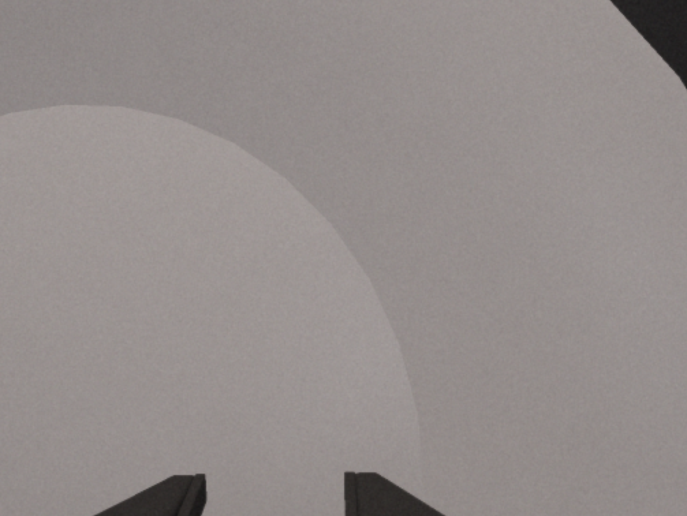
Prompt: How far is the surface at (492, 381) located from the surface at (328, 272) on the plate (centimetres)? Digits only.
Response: 3.5

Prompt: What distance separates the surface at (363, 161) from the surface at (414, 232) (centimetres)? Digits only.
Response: 1.6

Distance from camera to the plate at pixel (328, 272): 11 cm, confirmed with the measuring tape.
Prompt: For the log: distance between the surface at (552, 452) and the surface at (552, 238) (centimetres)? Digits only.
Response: 3.5

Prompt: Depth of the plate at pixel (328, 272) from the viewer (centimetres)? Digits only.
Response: 11

